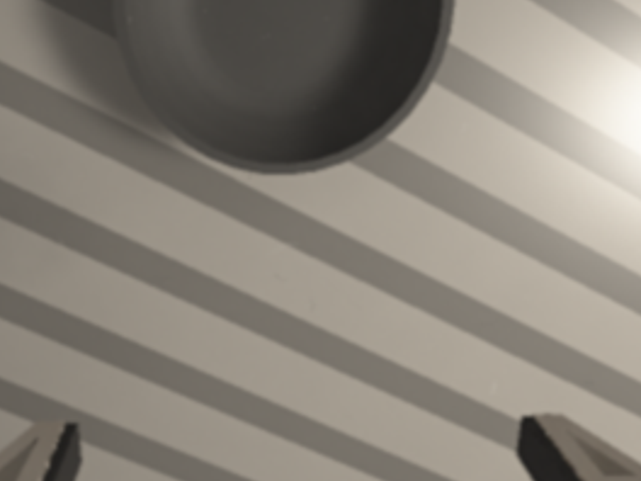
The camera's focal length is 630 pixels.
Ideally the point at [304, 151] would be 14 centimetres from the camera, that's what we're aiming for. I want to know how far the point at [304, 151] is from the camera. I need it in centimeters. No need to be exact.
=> Roughly 17 centimetres
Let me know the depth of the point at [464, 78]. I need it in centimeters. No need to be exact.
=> Roughly 19 centimetres
